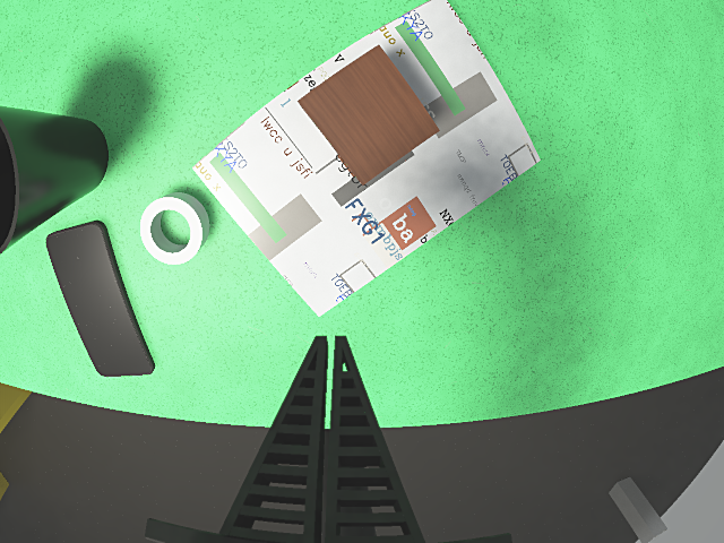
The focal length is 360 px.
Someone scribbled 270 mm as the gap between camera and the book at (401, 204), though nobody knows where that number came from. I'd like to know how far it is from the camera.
247 mm
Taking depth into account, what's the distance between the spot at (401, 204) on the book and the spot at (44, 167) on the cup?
227 mm
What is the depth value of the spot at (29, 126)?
124 mm
